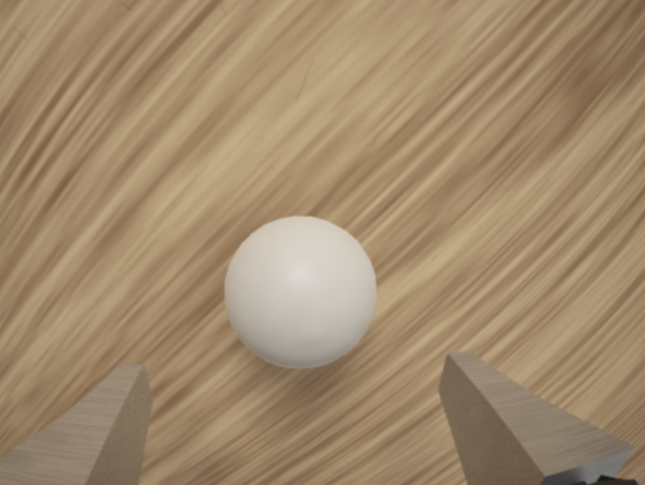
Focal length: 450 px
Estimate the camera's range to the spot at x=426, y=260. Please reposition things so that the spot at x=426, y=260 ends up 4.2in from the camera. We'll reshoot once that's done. Approximately 5.7in
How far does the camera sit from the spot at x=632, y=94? Approximately 5.3in
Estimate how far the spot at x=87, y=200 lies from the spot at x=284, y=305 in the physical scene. Approximately 2.7in
